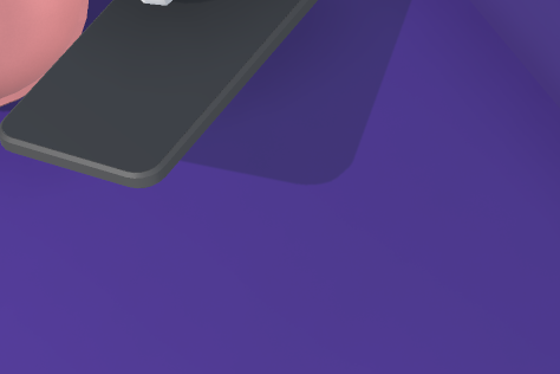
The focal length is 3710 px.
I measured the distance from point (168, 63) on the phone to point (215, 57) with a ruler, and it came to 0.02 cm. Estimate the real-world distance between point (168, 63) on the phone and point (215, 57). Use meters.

That 0.02 cm doesn't fit this picture. I'd estimate 0.02 m.

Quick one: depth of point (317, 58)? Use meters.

Approximately 1.56 m.

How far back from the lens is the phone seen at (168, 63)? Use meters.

That's 1.51 m.

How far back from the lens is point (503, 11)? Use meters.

Around 1.55 m.

